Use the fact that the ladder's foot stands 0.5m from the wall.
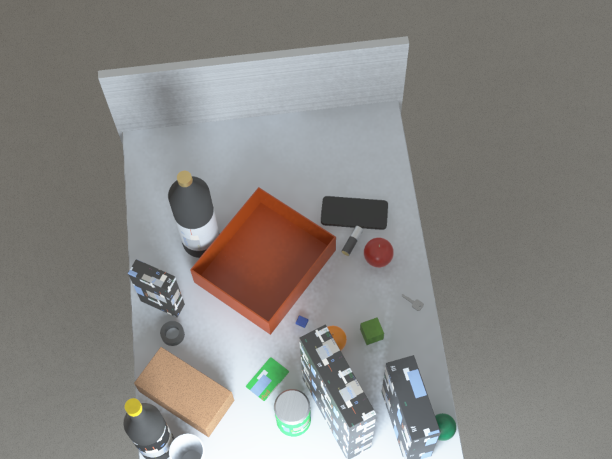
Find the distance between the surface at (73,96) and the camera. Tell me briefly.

I'd estimate 3.43m.

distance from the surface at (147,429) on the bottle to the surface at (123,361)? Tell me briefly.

About 1.08m apart.

